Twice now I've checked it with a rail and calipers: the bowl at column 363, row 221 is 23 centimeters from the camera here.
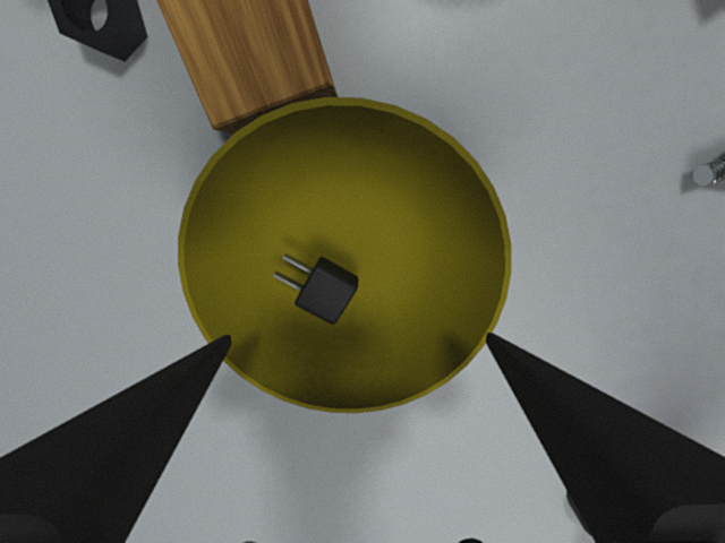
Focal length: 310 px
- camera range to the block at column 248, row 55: 17 centimeters.
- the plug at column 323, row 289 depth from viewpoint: 22 centimeters.
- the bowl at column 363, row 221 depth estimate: 23 centimeters.
